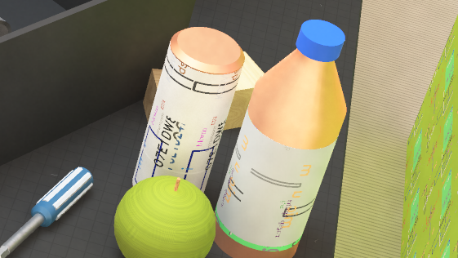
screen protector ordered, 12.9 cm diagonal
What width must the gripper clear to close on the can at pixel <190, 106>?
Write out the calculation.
Distance ~ 114.8 cm
Endpoints: (153, 102), (225, 121)
Size in pixels = sqrt((225 - 153)**2 + (121 - 102)**2) = 74 px
Focal length ~ 1640 px
Real size = distance * size in pixels / focal length = 114.8 * 74 / 1640 = 5.2 cm
